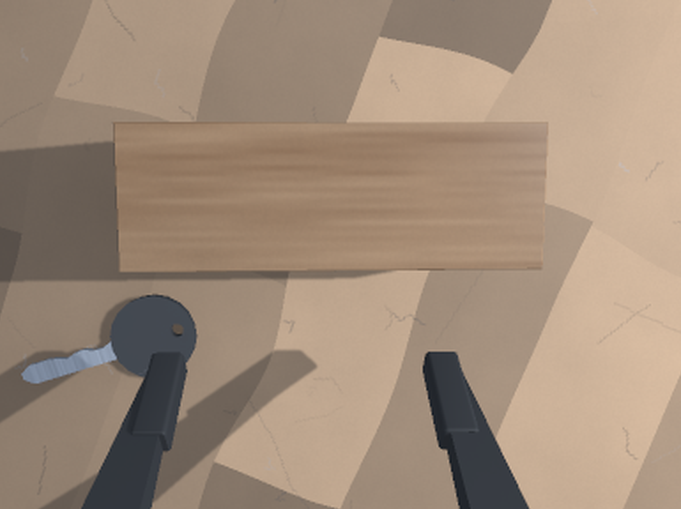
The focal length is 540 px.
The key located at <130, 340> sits 16 cm from the camera.
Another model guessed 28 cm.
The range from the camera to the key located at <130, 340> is 16 cm.
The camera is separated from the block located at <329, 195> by 13 cm.
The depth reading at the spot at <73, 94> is 16 cm.
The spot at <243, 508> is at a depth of 18 cm.
